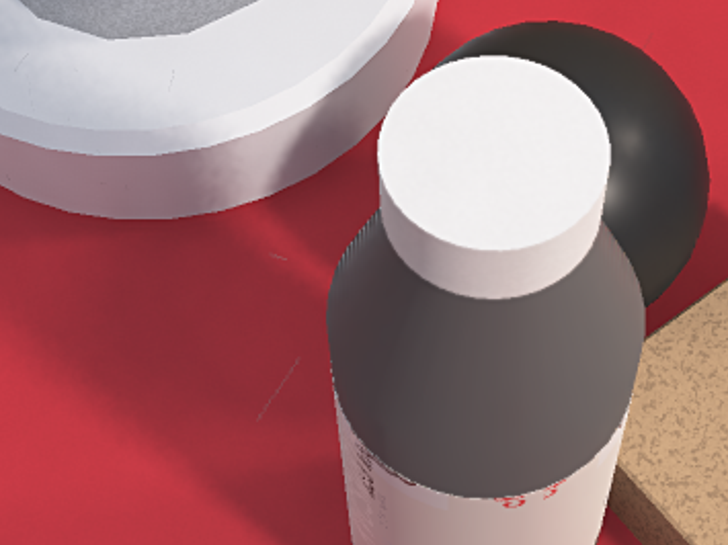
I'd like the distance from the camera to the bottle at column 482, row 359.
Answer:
Its depth is about 23.6cm.
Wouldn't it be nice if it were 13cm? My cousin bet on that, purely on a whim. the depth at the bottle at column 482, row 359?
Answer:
Roughly 23.6cm.
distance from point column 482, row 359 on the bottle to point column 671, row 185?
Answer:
~10.7cm
